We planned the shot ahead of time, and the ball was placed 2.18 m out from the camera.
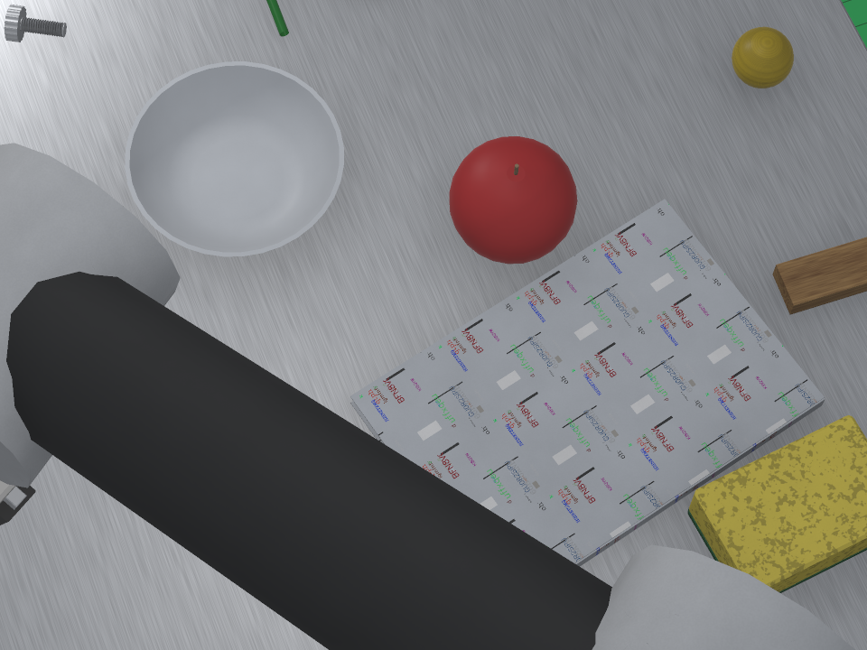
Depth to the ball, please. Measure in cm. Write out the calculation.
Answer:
Depth ≈ 218.0 cm (from the question)
Answer: 218.0 cm
